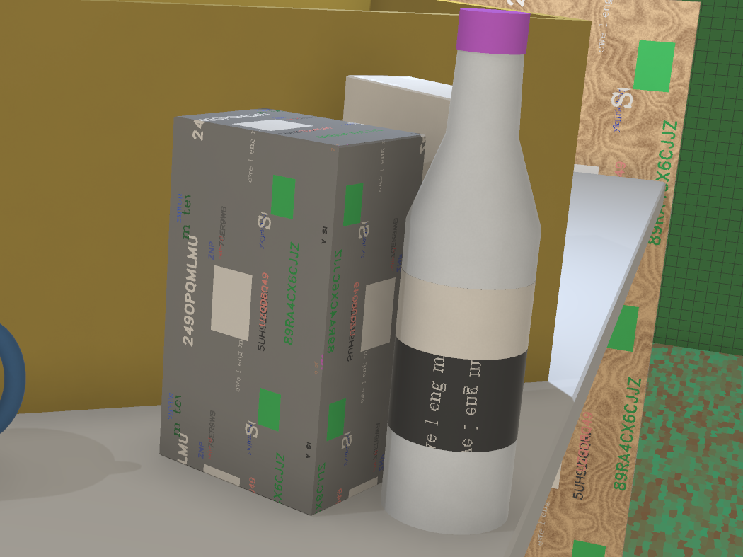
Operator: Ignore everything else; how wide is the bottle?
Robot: roughly 2.3 in
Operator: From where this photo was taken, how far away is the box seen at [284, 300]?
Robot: roughly 23.4 in
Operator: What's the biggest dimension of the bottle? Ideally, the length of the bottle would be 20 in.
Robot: roughly 9.1 in
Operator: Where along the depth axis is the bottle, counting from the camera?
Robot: roughly 22.3 in
